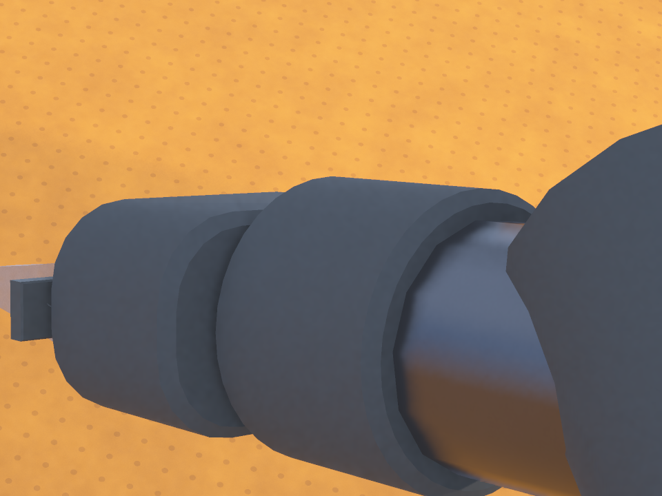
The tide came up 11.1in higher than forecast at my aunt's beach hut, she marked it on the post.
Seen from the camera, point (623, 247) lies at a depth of 11.5in.
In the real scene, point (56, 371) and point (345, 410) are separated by 50.9in, point to point.
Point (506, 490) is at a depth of 63.2in.
